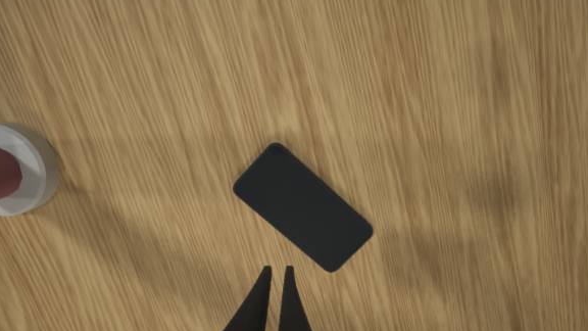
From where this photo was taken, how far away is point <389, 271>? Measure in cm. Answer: 34.3
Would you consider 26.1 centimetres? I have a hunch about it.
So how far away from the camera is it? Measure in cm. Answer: 34.3
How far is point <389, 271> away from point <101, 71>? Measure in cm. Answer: 35.5
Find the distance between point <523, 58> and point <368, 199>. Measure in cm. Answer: 20.2
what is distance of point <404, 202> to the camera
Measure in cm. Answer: 32.6
